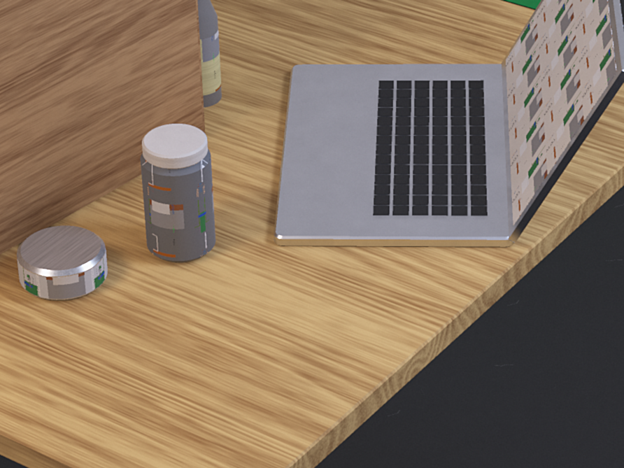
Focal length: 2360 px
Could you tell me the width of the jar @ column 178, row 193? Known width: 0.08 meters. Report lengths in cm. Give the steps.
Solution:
Physical span = 8.0 cm (given)
Answer: 8.0 cm
